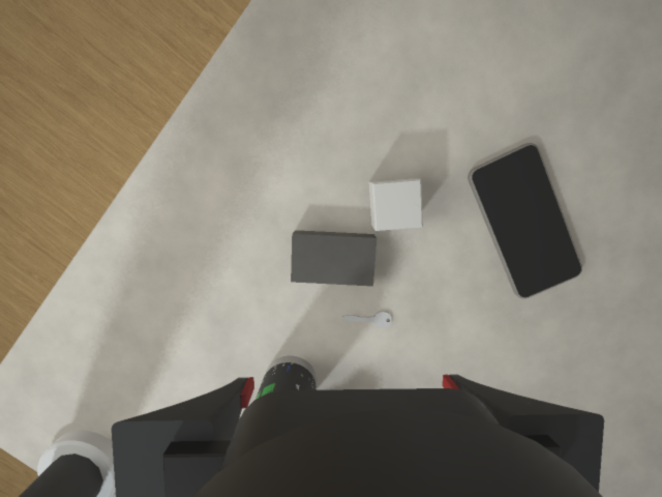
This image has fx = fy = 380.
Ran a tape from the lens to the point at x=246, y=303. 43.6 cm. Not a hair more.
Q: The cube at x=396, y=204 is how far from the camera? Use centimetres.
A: 36.5 centimeters.
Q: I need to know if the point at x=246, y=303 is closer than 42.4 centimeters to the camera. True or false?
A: False.
